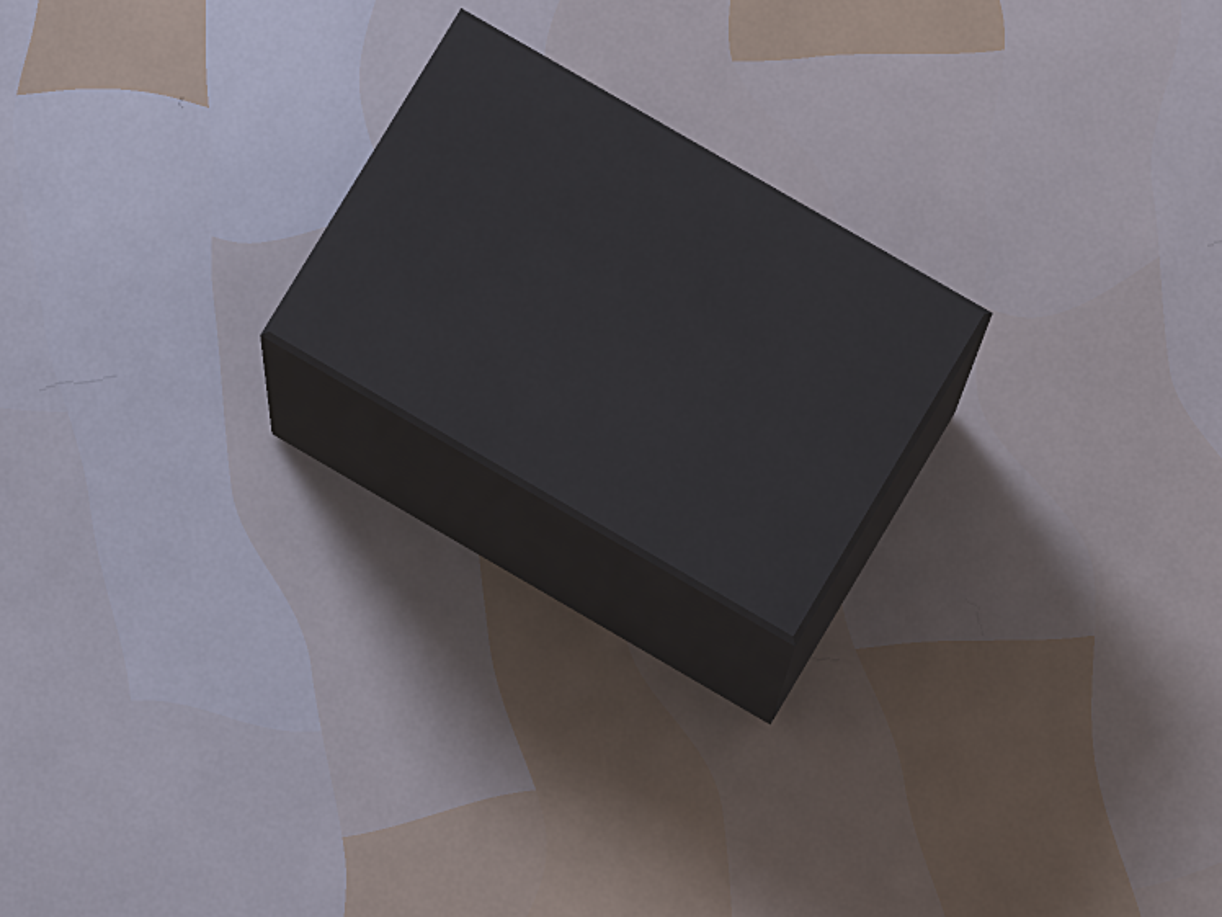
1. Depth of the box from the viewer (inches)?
Approx. 30.3 in
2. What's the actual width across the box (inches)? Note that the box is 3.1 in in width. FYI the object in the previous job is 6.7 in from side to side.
3.1 in
